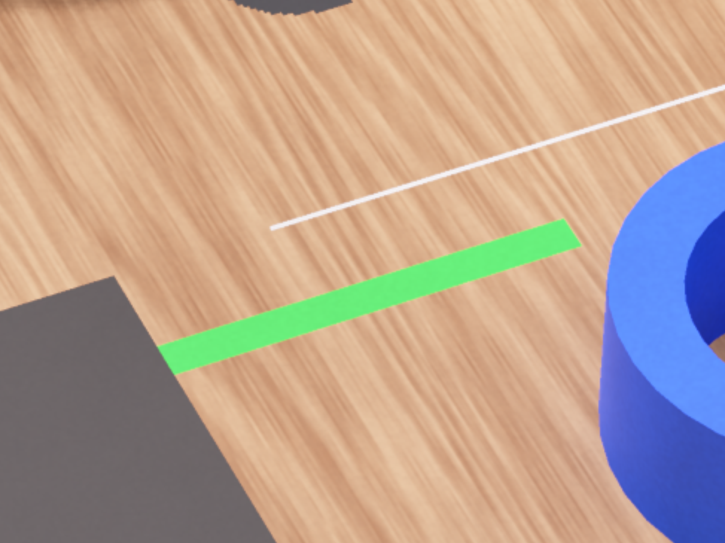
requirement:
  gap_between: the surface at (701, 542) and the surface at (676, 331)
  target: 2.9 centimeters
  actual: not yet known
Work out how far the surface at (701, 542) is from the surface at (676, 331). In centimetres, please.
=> It comes to 2.1 centimeters.
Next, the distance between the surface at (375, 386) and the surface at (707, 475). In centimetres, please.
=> My estimate is 4.1 centimeters.
